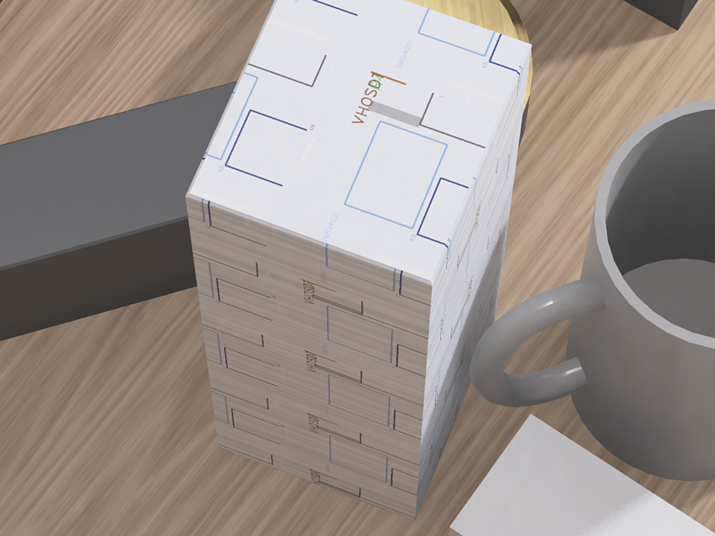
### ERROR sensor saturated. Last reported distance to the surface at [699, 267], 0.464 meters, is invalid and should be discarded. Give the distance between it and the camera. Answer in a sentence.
Relative to the camera, the surface at [699, 267] sits at a depth of 0.89 meters.

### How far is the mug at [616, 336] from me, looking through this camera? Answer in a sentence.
The mug at [616, 336] has a depth from the camera of 0.794 meters.

